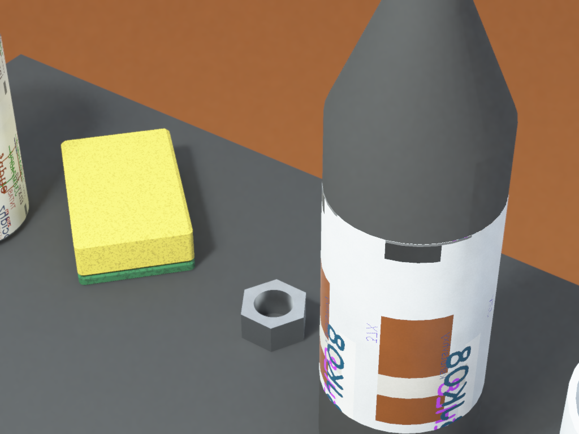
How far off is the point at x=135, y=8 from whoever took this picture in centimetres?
Around 262.4 cm
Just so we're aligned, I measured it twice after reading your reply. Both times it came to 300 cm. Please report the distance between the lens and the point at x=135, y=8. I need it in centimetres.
300 cm
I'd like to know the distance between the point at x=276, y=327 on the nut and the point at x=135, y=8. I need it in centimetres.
Around 232.5 cm
